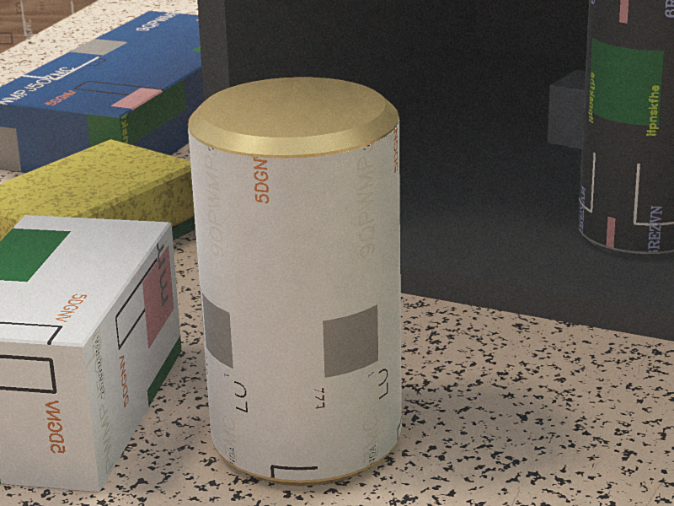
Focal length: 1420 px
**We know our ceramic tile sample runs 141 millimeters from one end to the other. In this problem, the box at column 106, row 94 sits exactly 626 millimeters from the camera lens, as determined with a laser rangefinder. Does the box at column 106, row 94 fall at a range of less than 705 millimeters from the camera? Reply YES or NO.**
YES.

